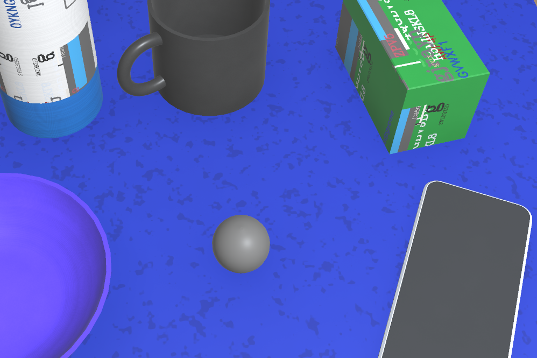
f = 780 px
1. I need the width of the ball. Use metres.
0.037
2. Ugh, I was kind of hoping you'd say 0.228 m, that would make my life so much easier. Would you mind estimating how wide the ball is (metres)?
0.037
